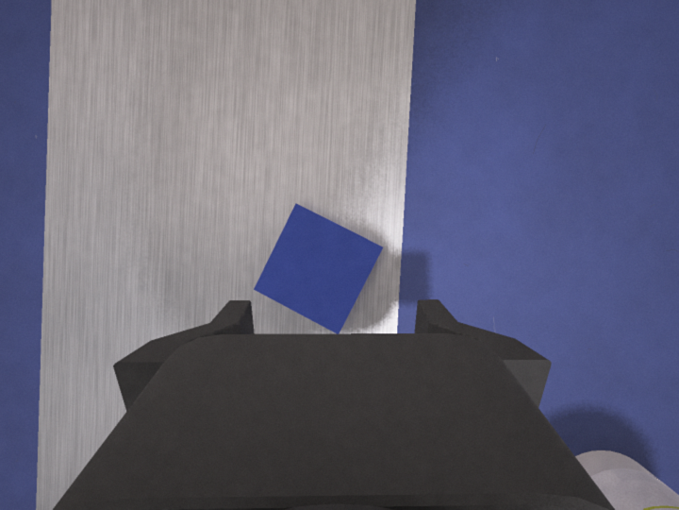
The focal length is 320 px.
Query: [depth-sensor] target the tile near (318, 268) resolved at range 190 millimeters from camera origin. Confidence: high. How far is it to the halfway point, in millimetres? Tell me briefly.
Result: That comes to 95 millimeters.
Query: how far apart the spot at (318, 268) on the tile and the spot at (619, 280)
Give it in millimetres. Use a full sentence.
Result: The 3D distance between the spot at (318, 268) on the tile and the spot at (619, 280) comes to 175 millimeters.
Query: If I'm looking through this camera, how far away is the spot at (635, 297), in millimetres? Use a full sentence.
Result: The range from the camera to the spot at (635, 297) is 183 millimeters.
